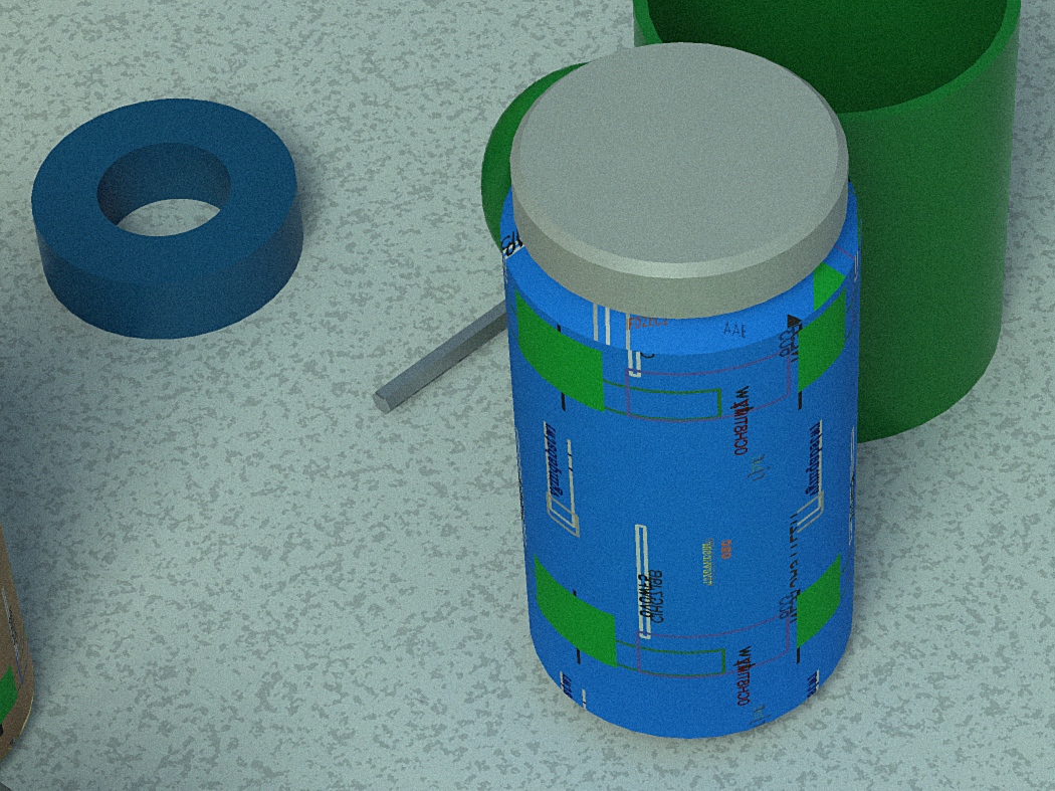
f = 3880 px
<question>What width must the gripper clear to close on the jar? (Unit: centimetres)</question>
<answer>6.9</answer>
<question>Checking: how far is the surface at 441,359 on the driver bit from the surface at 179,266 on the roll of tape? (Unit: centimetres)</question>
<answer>6.5</answer>
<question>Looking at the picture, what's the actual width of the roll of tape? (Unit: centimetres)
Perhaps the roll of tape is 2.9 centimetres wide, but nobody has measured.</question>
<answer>6.2</answer>
